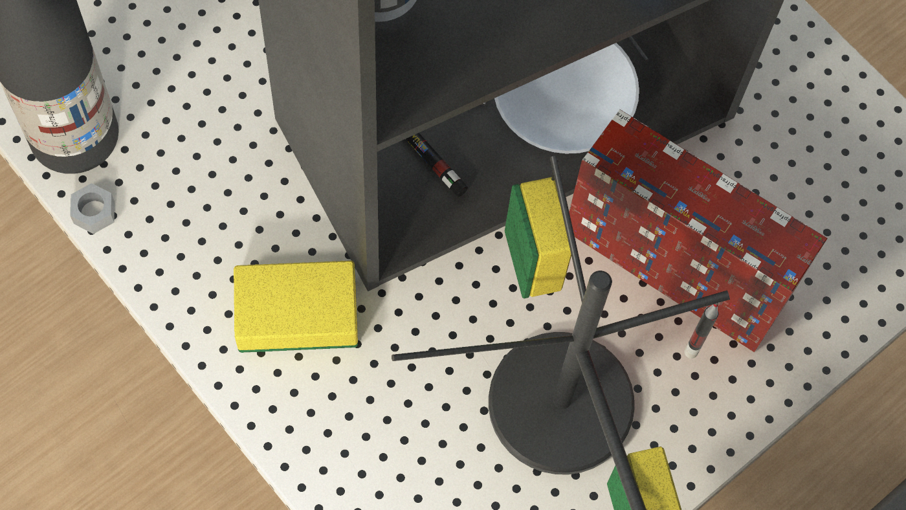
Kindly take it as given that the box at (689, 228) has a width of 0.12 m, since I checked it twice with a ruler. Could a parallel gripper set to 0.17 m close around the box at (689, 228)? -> Yes.
